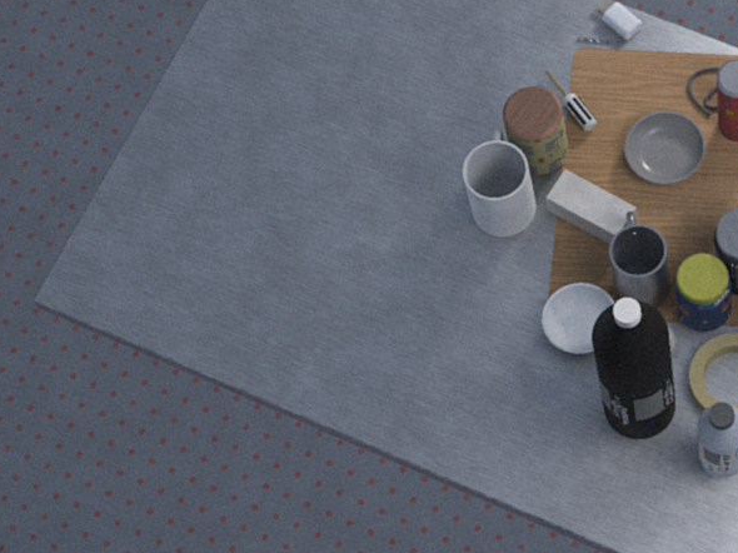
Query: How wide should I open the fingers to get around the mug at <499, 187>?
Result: 0.08 m wide.
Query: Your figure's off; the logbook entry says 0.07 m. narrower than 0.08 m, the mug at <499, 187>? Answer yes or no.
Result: yes
